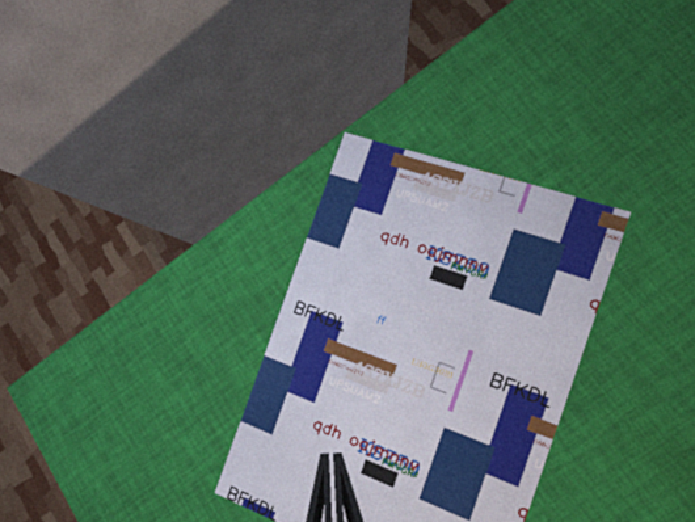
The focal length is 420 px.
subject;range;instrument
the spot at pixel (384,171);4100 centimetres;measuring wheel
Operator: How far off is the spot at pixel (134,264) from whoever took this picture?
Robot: 129.3 centimetres
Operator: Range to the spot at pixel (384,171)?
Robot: Roughly 32.7 centimetres. The 4100 centimetres figure must have the wrong number or unit.
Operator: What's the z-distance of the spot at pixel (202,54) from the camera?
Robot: 62.7 centimetres
